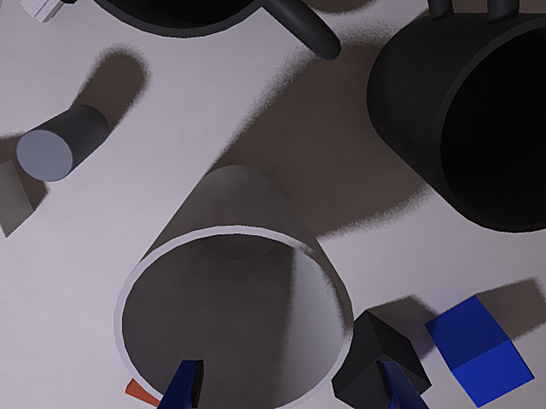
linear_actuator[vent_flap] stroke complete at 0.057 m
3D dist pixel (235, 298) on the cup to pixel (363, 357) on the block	0.088 m.
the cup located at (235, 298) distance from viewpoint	0.245 m.
